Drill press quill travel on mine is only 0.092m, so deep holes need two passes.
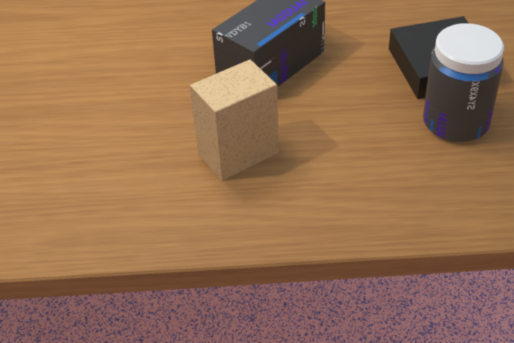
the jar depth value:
0.817m
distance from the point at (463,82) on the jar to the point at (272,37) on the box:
0.211m
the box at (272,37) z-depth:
0.89m
